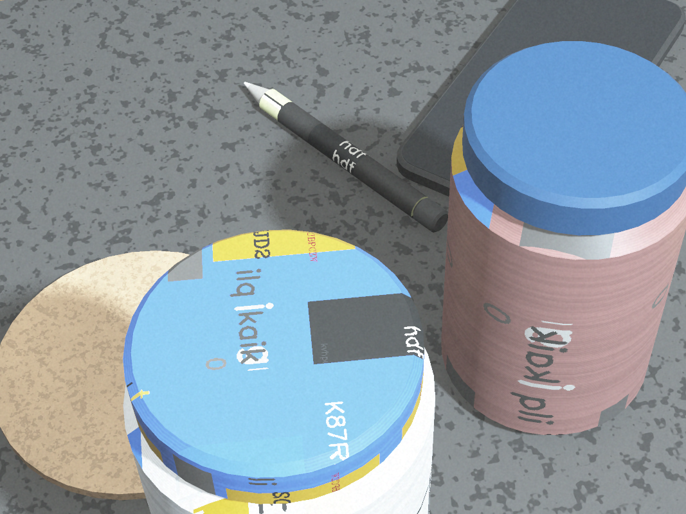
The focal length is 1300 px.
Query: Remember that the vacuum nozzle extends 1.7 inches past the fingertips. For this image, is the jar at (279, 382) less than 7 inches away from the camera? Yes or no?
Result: No
